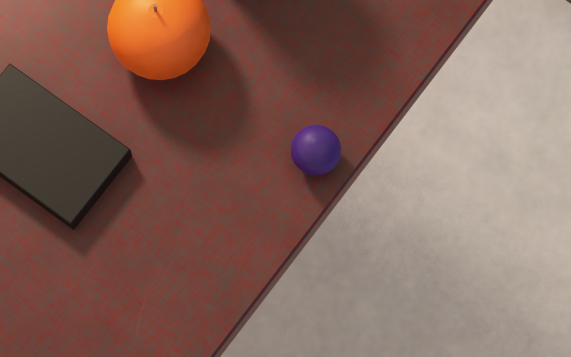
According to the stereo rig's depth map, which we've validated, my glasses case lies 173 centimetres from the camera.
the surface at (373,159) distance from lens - 218 centimetres.
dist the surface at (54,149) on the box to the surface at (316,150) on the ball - 21 centimetres.
